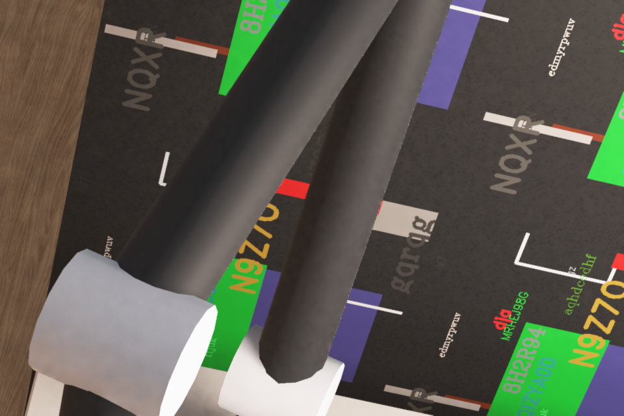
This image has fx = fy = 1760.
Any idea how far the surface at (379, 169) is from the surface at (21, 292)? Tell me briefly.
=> approx 1696 millimetres
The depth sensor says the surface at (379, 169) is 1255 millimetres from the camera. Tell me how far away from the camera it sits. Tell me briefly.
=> The depth is 1255 millimetres.
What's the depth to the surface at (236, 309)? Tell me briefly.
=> That's 1649 millimetres.
